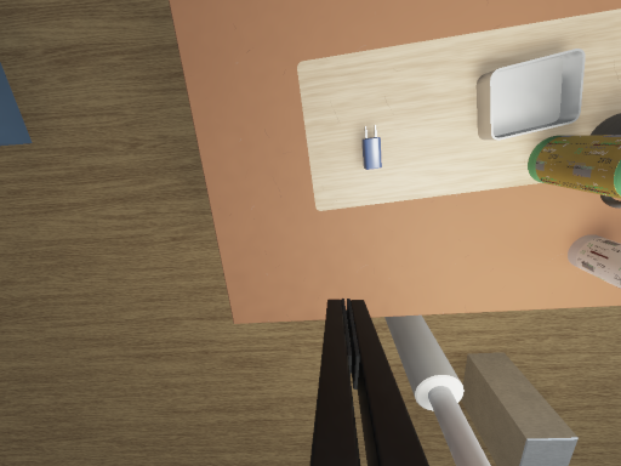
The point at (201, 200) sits 117.3cm from the camera.
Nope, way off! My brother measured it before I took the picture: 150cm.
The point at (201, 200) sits 150cm from the camera.
